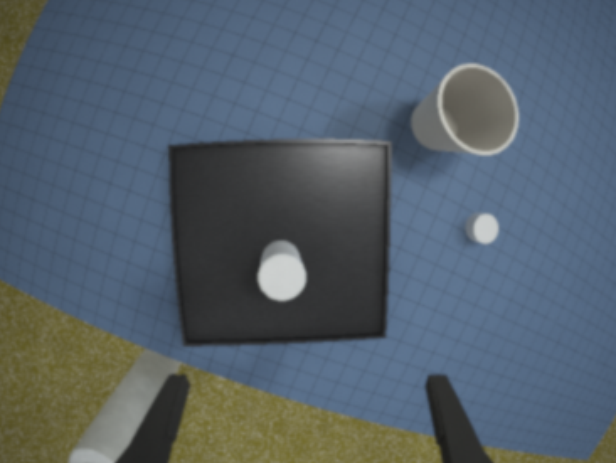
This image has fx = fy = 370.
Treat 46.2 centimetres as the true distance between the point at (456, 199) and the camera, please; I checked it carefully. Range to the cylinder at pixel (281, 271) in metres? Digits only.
0.347
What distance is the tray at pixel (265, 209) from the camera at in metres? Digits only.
0.44
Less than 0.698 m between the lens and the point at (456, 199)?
yep
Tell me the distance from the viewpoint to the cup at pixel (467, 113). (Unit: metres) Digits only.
0.421
